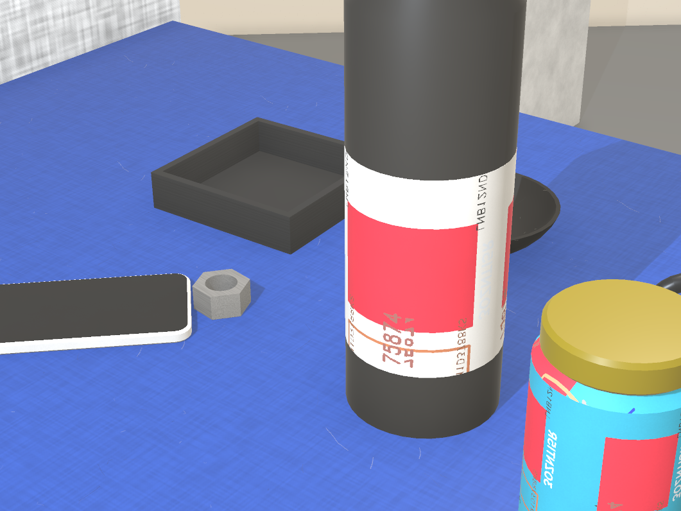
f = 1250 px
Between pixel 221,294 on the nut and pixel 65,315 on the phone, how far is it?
About 9.8 centimetres, straight-line.
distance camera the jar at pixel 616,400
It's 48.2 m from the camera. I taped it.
Roughly 48.2 centimetres. The 48.2 m figure must have the wrong number or unit.
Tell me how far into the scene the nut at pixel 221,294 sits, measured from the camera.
About 77.9 centimetres.
